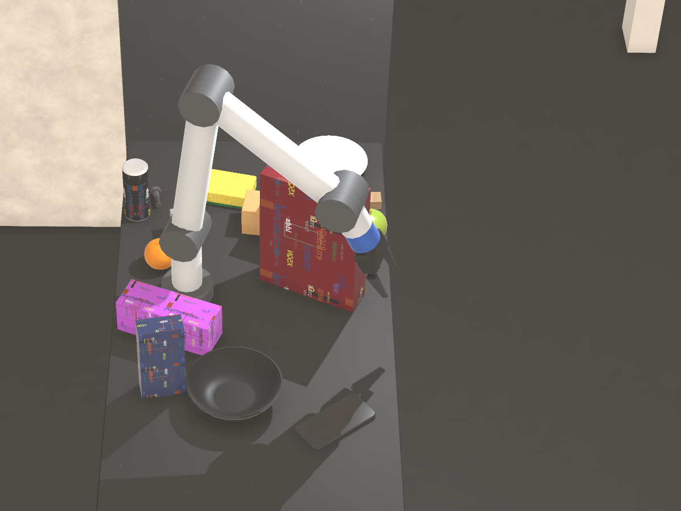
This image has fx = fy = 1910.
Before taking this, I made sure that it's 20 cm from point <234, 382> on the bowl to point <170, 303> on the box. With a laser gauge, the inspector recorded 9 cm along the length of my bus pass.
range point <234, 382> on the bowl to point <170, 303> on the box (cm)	20
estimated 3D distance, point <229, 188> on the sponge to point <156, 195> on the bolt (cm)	15
